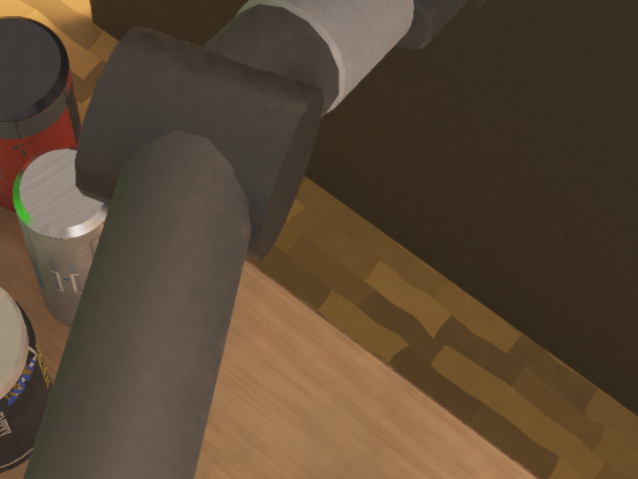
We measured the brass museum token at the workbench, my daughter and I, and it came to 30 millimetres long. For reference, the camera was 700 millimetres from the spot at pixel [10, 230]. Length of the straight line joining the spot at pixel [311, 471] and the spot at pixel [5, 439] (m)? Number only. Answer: 0.137
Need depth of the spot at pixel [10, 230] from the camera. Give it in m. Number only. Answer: 0.7
